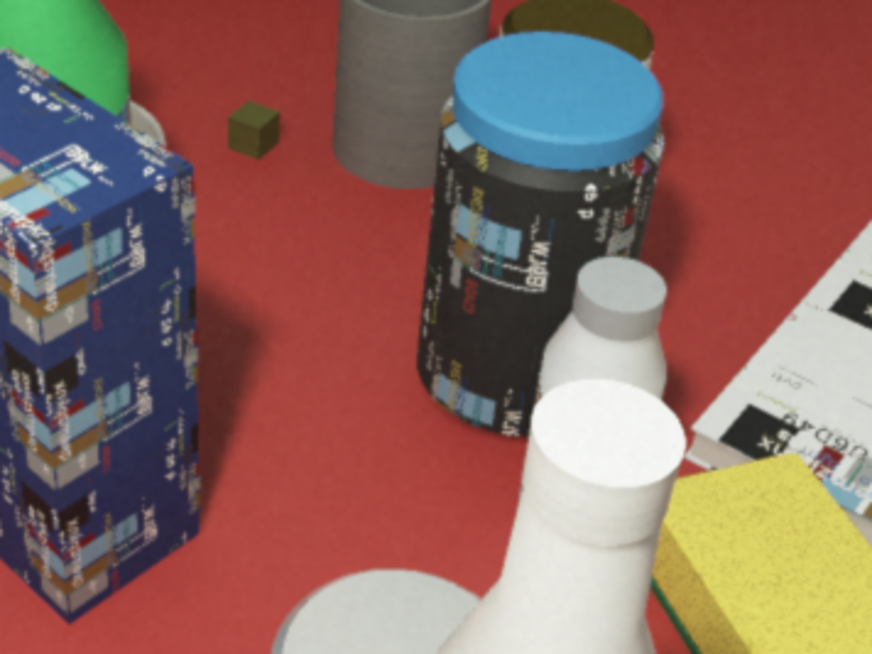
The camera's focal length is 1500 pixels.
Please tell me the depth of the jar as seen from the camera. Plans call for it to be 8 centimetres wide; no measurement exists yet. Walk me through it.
Actual span ≈ 8.0 cm
Endpoints: (431, 211), (637, 255)
Span in pixels = √((637 − 431)² + (255 − 211)²) = 211 px
Depth = focal length × actual span ÷ span in pixels = 1500 × 8.0 ÷ 211 = 56.9 cm
